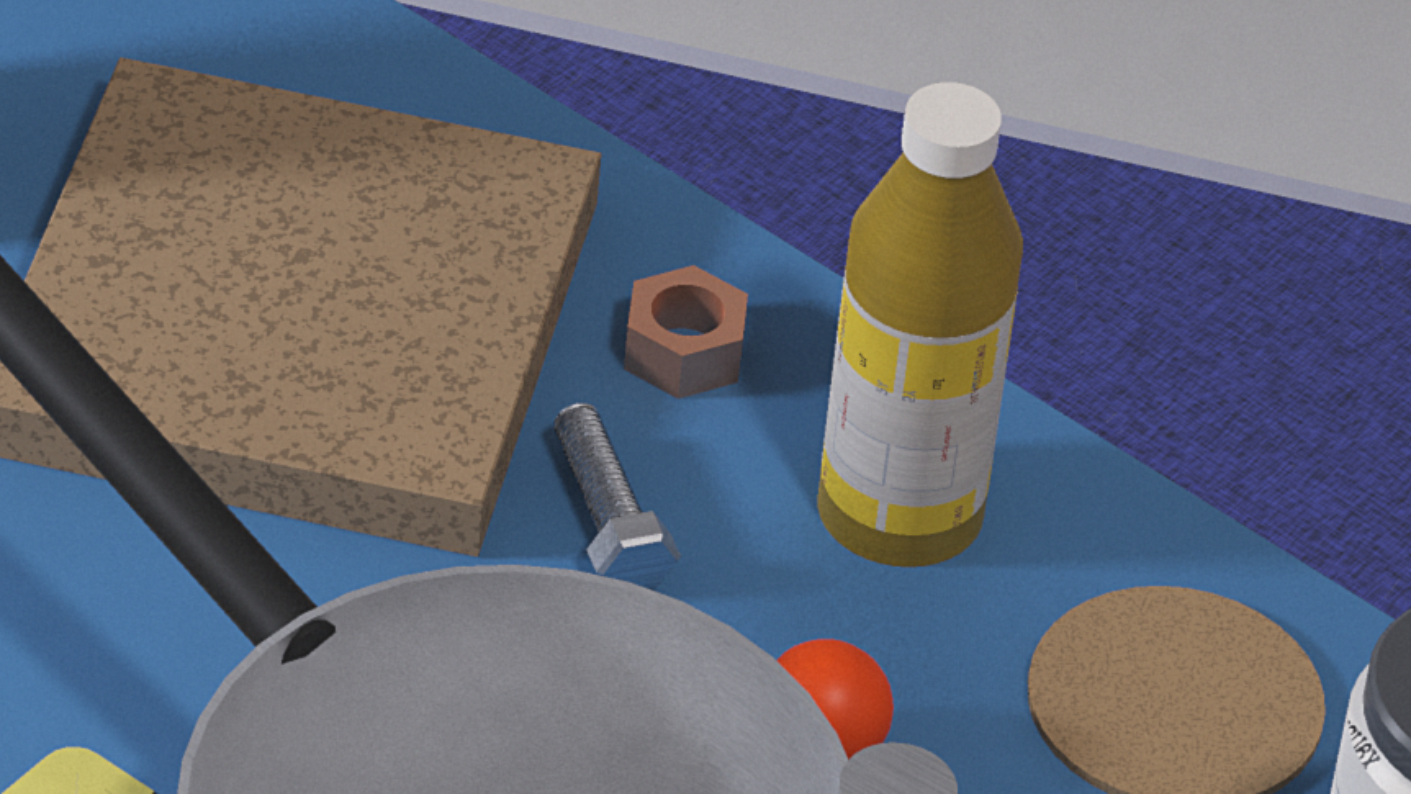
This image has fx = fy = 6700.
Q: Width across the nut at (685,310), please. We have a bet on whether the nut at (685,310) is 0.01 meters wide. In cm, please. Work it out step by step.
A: Distance from the camera ≈ 223.5 cm
Edges: (629, 325), (741, 338)
Size in pixels = √((741 − 629)² + (338 − 325)²) = 113 px
Actual size = distance from the camera × size in pixels ÷ focal length = 223.5 × 113 ÷ 6700 = 3.8 cm
